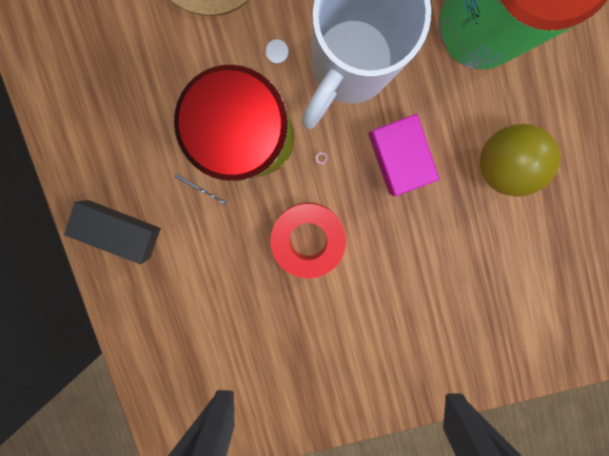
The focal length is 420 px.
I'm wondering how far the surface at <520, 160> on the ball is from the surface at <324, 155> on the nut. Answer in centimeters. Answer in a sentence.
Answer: It comes to 14.9 centimetres.
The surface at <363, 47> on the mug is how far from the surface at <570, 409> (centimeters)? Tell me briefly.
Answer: Estimated: 141.3 centimetres.
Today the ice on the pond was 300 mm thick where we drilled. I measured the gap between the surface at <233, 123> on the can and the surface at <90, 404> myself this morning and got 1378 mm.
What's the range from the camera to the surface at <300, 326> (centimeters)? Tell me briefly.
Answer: 38.6 centimetres from the camera.
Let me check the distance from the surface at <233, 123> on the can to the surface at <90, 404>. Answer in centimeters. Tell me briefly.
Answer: 137.8 centimetres
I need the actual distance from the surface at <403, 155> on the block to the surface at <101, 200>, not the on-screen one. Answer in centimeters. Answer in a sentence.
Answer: It comes to 26.1 centimetres.
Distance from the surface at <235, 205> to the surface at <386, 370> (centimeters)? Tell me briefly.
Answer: 20.5 centimetres
